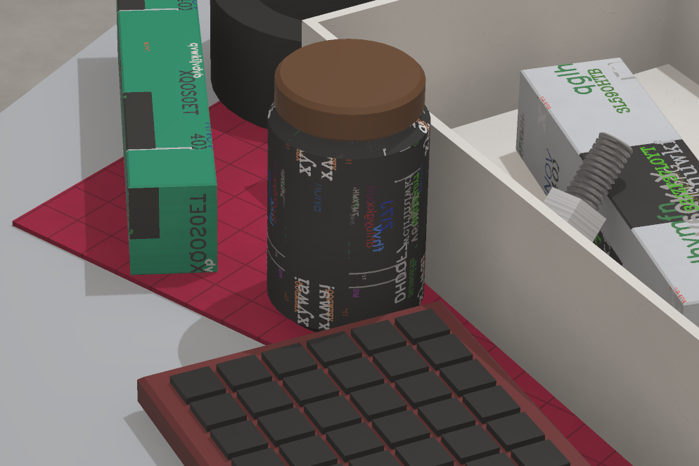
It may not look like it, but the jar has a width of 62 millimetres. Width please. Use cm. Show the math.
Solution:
Physical size: about 6.2 cm (given)
There's nothing to calculate: the width is 6.2 cm.
